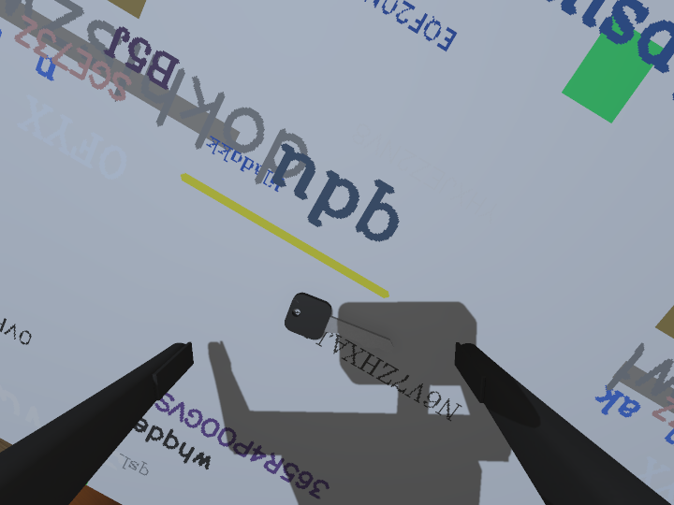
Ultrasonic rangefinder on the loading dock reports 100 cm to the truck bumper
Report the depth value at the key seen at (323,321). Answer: 13.7 cm.
